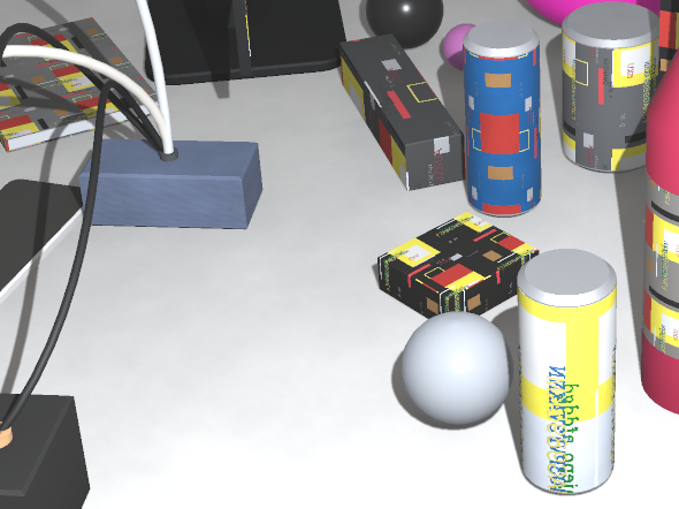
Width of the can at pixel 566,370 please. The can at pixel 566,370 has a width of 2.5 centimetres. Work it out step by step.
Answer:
Physical size = 2.5 cm (as stated)
Answer: 2.5 cm
